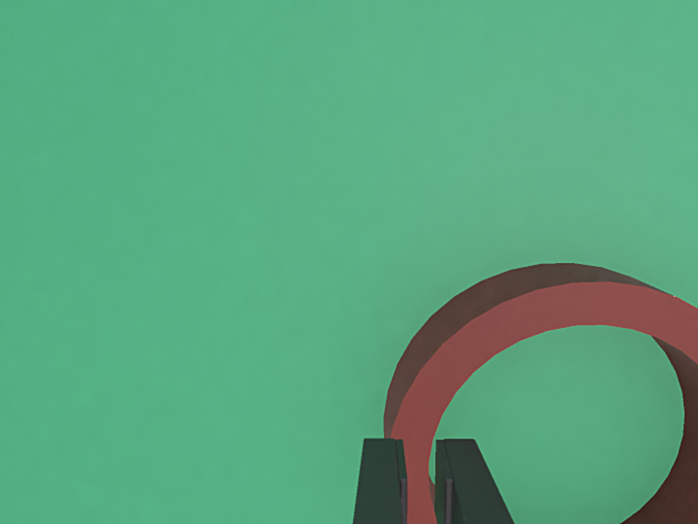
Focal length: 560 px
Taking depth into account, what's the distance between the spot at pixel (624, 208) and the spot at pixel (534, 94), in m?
Looks like 0.039 meters.

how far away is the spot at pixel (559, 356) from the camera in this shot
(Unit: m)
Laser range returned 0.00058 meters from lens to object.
About 0.159 meters, going by the photo. Is 0.00058 meters a typo?

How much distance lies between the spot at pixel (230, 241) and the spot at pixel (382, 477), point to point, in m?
Roughly 0.08 meters.

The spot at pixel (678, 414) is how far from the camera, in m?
Looks like 0.162 meters.

